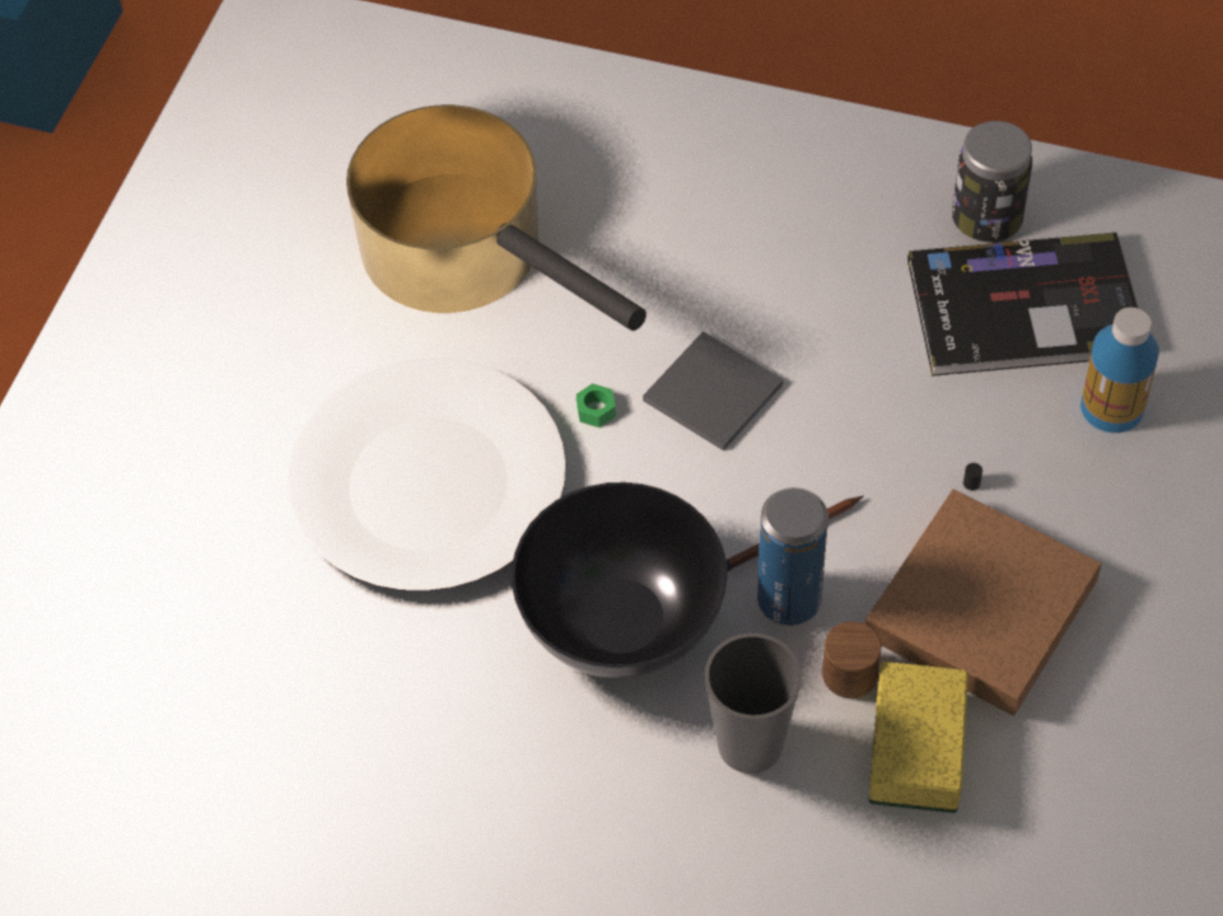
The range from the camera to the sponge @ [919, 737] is 1.9 m.
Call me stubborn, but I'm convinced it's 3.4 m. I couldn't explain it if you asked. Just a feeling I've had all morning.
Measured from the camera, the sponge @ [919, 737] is 1.9 m away.
